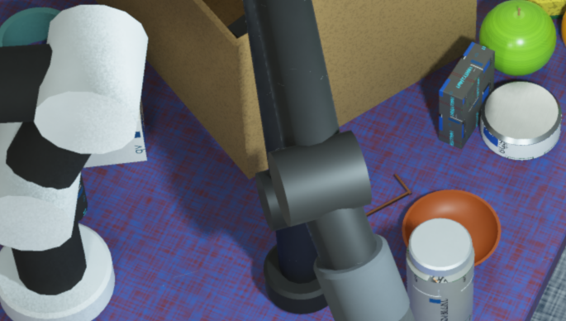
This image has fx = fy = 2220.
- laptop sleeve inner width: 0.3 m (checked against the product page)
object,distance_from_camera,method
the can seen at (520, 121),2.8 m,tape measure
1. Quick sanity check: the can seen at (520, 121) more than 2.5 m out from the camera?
Yep
